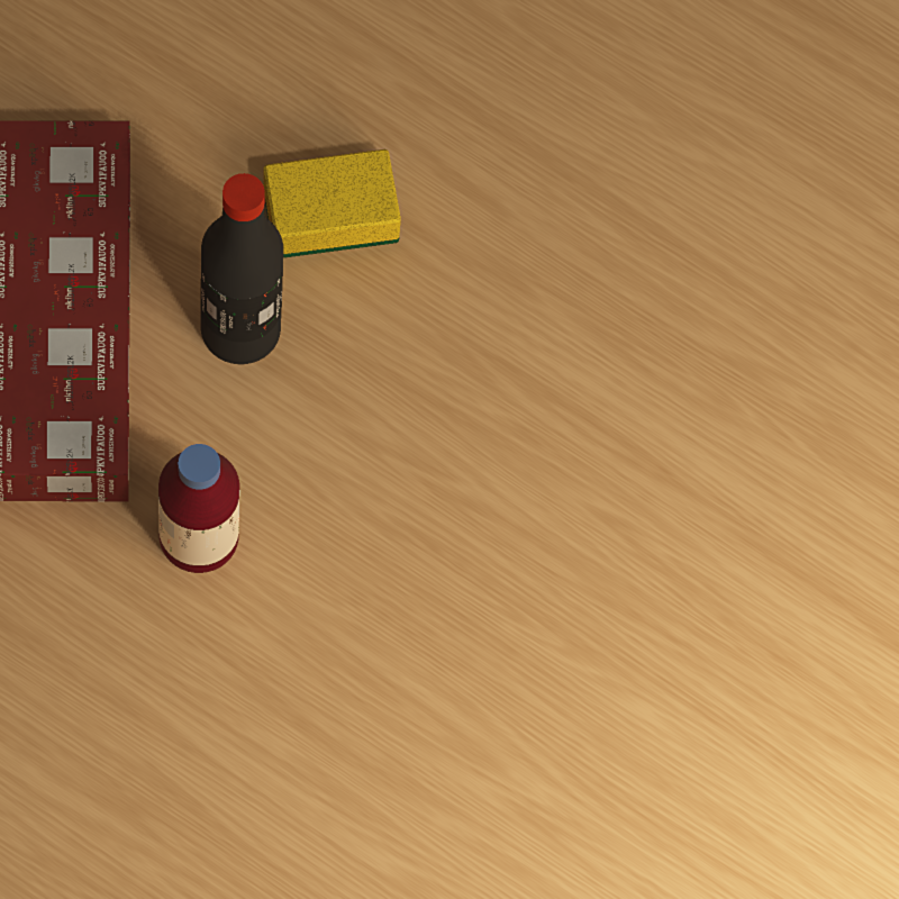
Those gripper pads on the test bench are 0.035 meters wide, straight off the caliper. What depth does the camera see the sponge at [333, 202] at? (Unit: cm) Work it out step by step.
True span ~ 9.7 cm
Edge pixels: (267, 212), (395, 195)
Span in pixels = sqrt((395 - 267)**2 + (212 - 195)**2) = 129 px
Focal length ~ 5650 px
Distance from the camera = focal length * true span / span in pixels = 5650 * 9.7 / 129 = 424.8 cm
